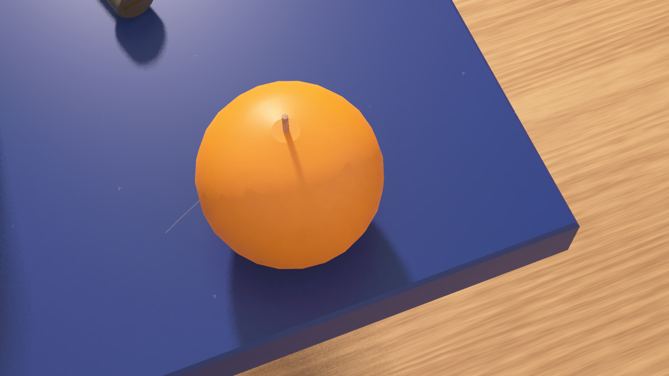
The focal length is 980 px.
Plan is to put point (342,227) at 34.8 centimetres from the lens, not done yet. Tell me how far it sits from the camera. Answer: Approx. 38.6 centimetres.
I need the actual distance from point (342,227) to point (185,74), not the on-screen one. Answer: Approx. 14 centimetres.
